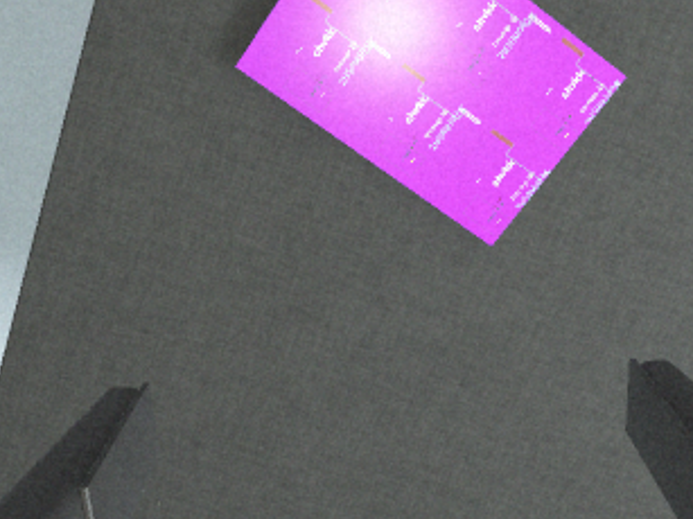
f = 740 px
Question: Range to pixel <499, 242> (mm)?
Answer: 430mm

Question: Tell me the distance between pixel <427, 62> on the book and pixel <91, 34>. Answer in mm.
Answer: 180mm

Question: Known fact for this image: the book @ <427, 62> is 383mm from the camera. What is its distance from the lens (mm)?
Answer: 383mm

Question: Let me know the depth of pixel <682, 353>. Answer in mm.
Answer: 450mm

